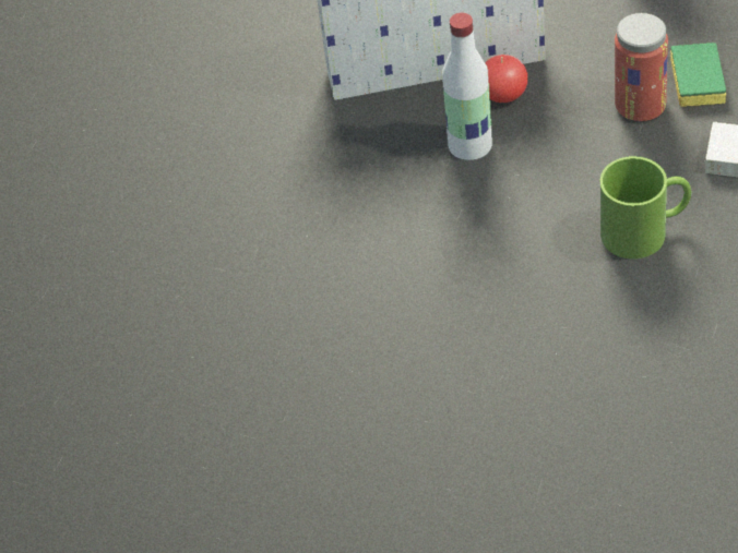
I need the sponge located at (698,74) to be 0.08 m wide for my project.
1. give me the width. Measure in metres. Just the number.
0.07
